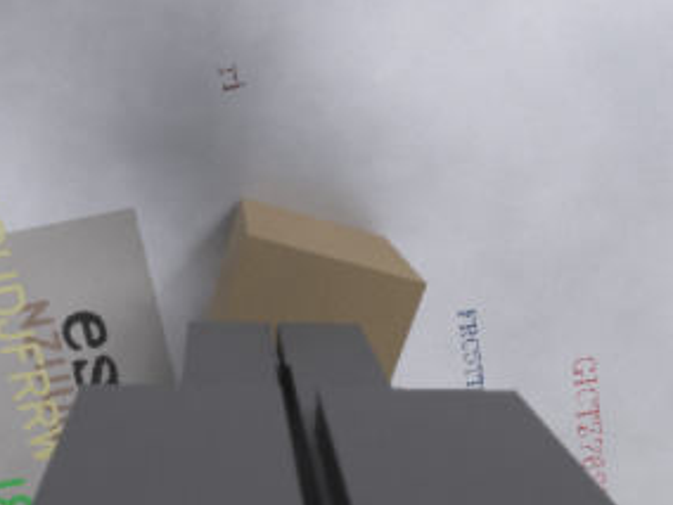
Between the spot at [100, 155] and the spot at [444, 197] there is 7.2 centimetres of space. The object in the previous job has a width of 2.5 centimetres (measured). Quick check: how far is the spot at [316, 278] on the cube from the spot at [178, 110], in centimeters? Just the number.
4.8
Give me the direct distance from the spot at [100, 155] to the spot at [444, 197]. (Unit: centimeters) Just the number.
7.2
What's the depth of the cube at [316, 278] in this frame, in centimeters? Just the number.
12.2
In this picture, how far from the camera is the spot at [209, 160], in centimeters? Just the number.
14.5
